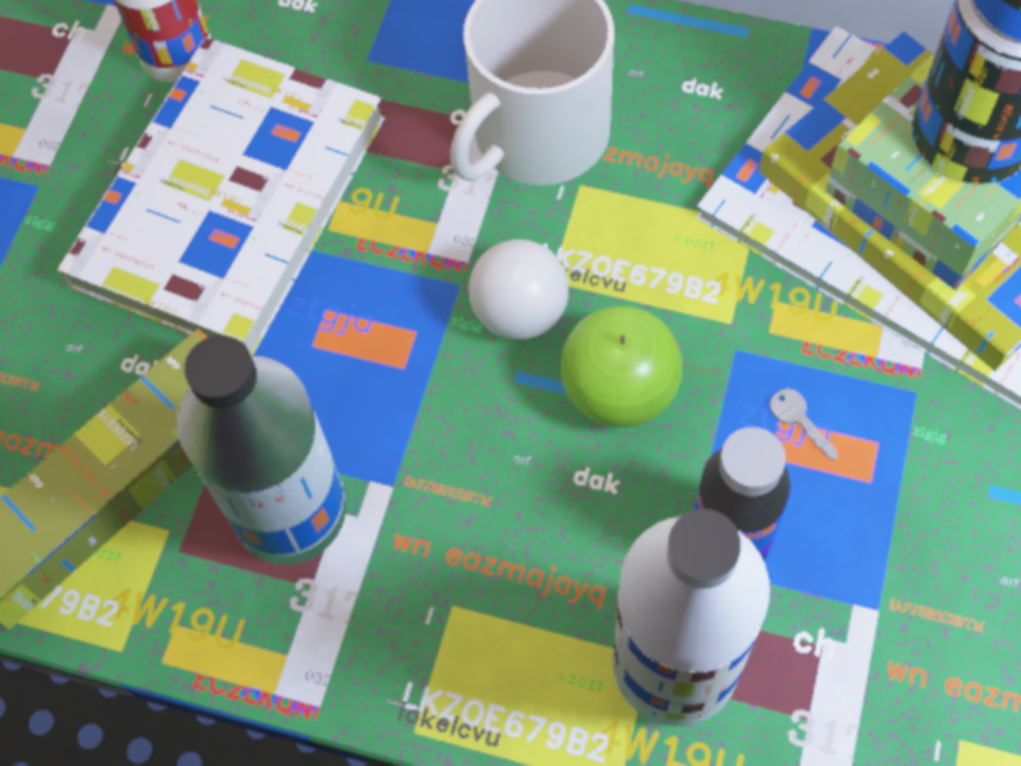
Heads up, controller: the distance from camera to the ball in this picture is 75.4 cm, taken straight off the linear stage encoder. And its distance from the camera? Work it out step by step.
Distance ≈ 75.4 cm, as given
No estimate is needed, so the answer is 75.4 cm.
